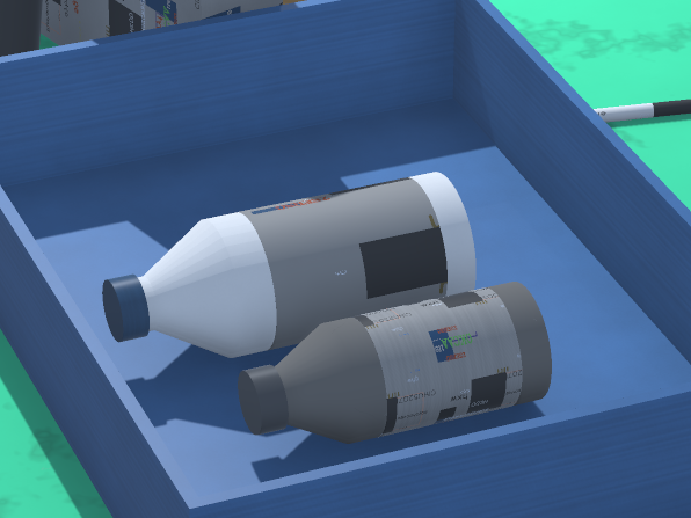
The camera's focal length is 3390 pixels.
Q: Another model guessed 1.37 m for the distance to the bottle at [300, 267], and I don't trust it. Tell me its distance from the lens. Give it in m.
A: 1.58 m
